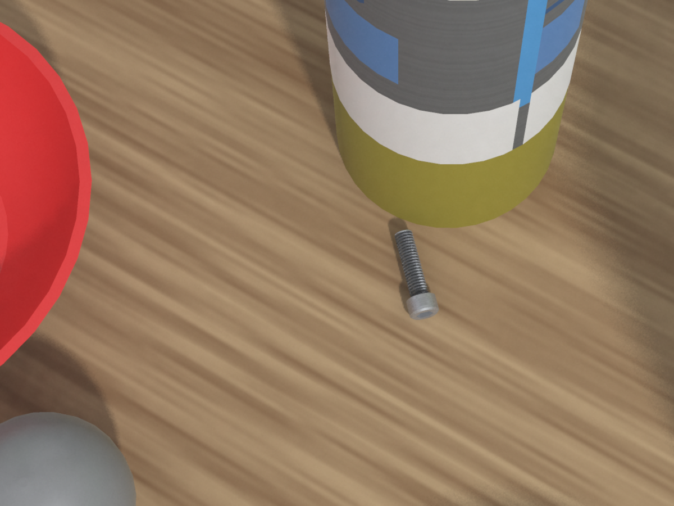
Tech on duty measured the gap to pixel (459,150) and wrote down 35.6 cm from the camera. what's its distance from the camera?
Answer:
35.6 cm
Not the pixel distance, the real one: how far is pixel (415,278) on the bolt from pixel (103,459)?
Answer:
9.5 cm
